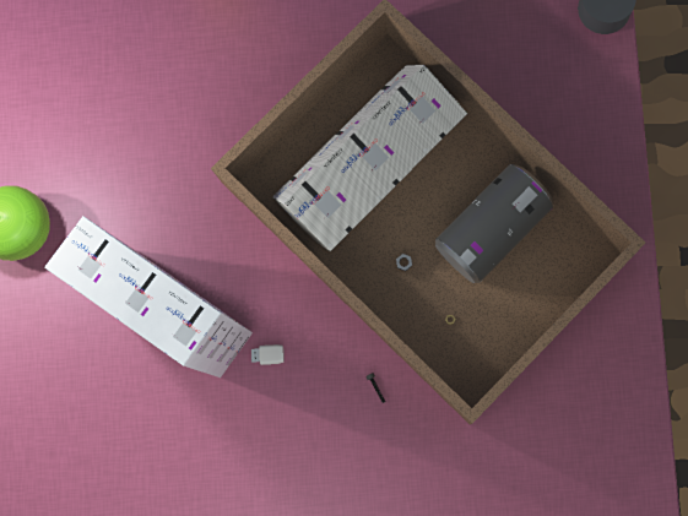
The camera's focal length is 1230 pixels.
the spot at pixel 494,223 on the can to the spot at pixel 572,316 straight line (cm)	12.6
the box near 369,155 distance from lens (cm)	128.3
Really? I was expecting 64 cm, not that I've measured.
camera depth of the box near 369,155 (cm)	128.3
